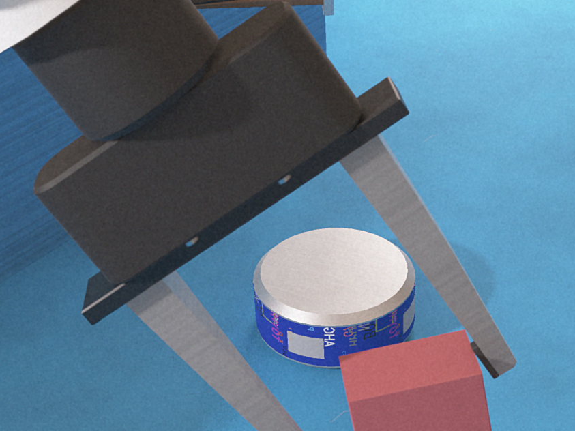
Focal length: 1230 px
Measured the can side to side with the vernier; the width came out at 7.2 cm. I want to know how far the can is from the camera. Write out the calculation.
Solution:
Physical size ~ 7.2 cm (as stated)
Opposite edges: (254, 298), (415, 298)
Size in pixels = 415 - 254 = 161 px
Depth = focal length * physical size / size in pixels = 1230 * 7.2 / 161 = 55.0 cm
